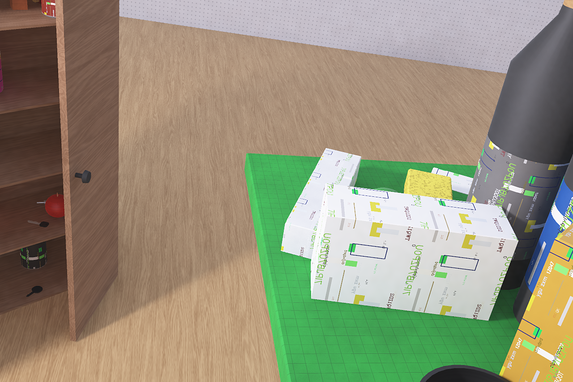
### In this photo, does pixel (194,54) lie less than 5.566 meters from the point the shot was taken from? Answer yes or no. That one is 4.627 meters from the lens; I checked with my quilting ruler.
Yes.

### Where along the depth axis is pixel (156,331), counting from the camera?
That's 2.177 meters.

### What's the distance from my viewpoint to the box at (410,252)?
0.836 meters from the camera.

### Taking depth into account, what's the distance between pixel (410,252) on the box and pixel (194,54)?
It comes to 4.019 meters.

